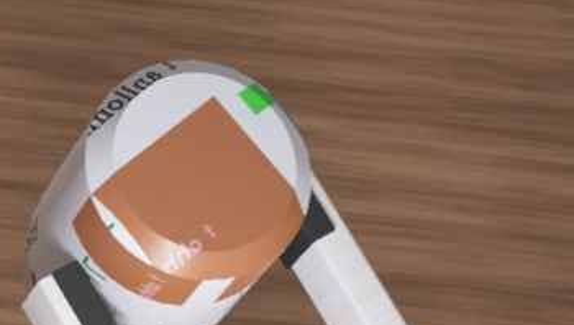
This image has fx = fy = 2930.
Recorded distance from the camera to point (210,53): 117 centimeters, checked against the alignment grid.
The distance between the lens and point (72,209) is 85 centimeters.
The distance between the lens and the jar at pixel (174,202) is 83 centimeters.
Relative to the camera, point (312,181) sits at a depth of 89 centimeters.
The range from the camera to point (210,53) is 117 centimeters.
